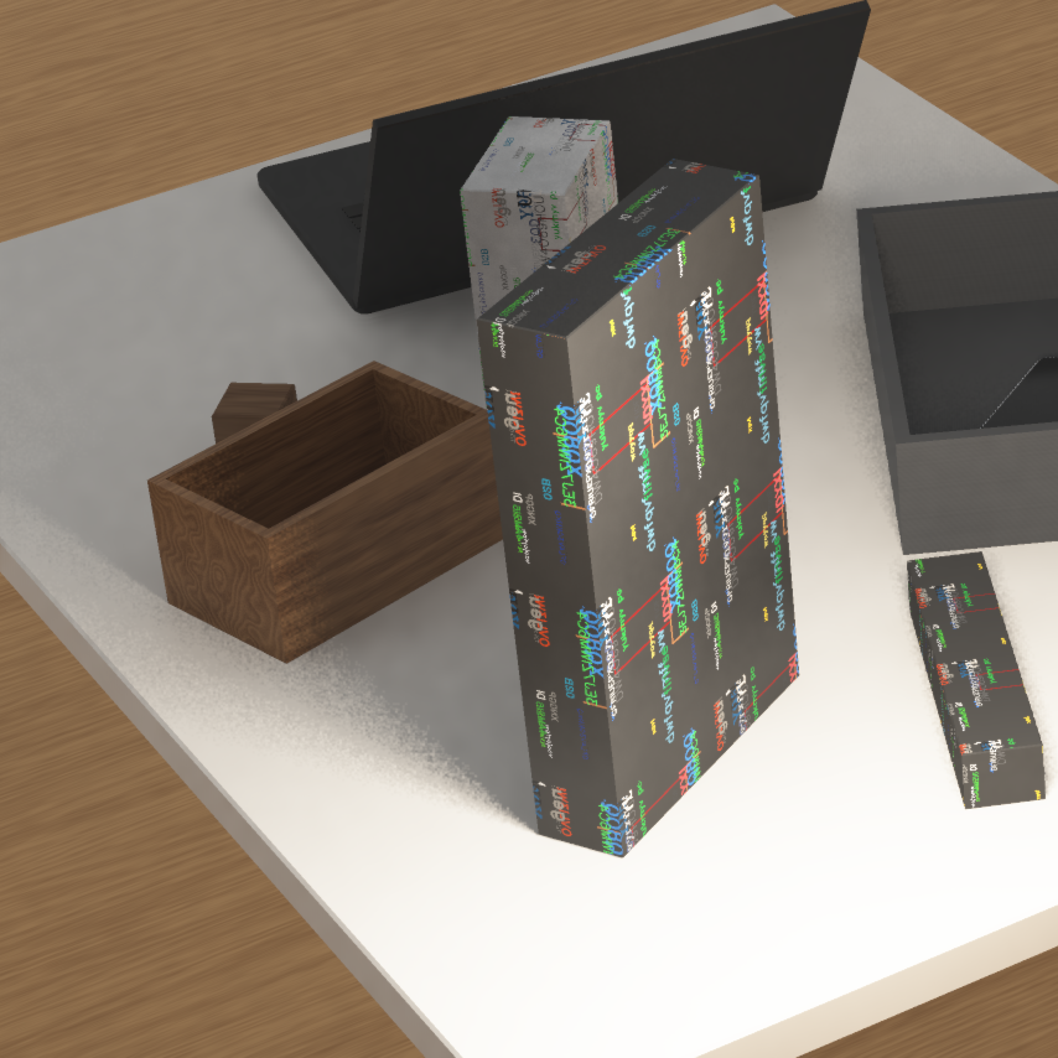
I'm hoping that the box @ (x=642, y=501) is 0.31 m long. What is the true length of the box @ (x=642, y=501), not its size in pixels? 0.33 m
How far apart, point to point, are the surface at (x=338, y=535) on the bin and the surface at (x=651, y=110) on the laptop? 0.42 m
